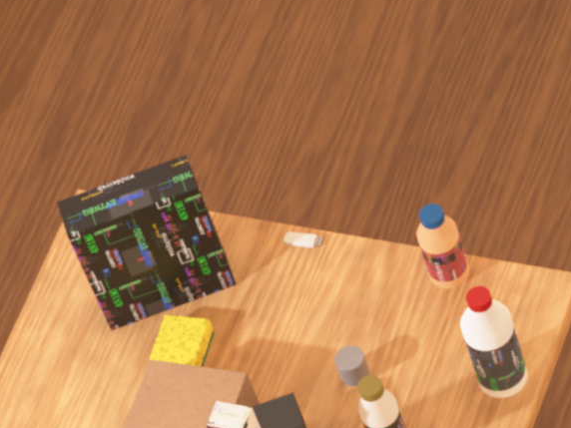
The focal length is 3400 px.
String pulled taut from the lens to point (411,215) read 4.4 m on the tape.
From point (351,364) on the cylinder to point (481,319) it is 0.17 m.
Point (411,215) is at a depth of 4.4 m.
